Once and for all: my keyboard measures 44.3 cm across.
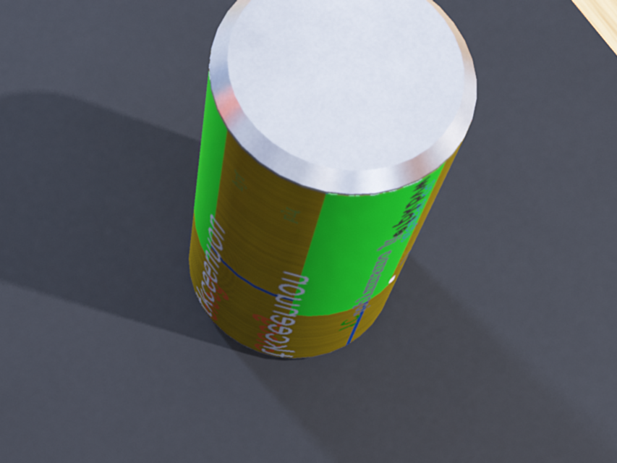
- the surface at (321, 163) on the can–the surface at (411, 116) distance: 2.6 cm
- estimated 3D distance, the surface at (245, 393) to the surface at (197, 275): 4 cm
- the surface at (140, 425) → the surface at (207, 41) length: 14.1 cm
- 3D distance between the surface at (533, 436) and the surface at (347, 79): 15.3 cm
